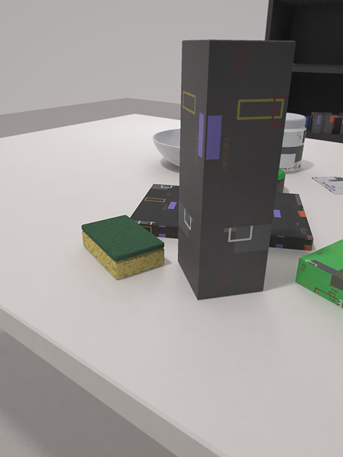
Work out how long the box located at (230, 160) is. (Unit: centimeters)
It comes to about 21.1 centimetres.
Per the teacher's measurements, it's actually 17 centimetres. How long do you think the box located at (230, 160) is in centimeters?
17 centimetres end to end.
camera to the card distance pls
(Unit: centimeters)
The camera is 52.8 centimetres from the card.
